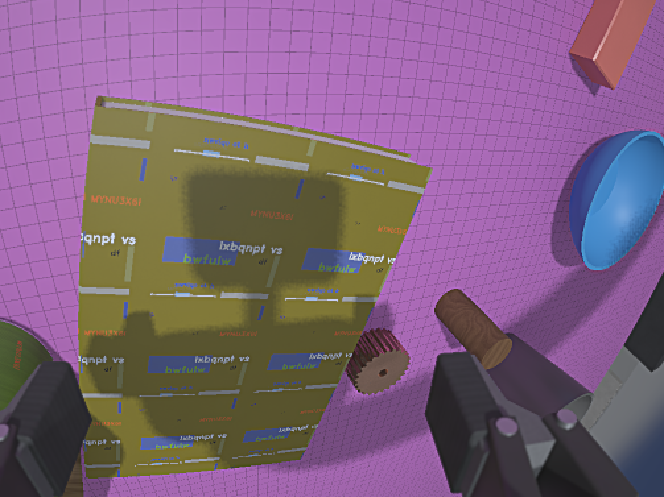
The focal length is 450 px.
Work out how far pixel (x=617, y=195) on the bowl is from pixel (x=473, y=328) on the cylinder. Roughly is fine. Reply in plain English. A string stretched from pixel (x=617, y=195) on the bowl to pixel (x=473, y=328) on the cylinder would measure 18 centimeters.
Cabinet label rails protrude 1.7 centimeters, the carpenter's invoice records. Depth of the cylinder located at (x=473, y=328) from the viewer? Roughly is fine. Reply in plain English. Measured from the camera, the cylinder located at (x=473, y=328) is 27 centimeters away.
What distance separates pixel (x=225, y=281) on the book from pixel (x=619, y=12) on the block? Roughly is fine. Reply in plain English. A string stretched from pixel (x=225, y=281) on the book to pixel (x=619, y=12) on the block would measure 27 centimeters.
